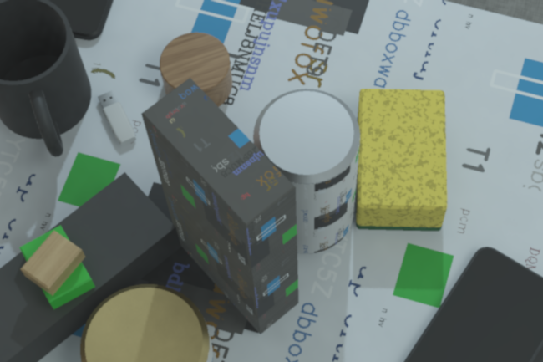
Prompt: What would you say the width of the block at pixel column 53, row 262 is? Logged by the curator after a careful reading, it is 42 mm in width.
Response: 42 mm

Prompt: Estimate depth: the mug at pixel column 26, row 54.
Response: about 1023 mm

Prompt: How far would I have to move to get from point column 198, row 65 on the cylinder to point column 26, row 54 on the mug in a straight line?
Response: about 168 mm

